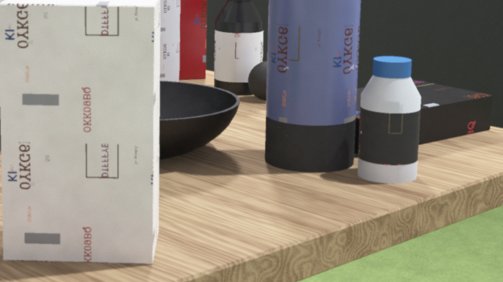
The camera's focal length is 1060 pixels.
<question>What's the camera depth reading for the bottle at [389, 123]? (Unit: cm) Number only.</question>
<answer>83.4</answer>
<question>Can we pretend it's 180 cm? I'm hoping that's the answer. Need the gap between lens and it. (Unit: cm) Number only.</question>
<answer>83.4</answer>
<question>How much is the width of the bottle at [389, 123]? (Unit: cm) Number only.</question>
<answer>4.7</answer>
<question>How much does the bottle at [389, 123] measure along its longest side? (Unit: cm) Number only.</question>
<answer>10.1</answer>
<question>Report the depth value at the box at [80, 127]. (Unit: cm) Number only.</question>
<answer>64.5</answer>
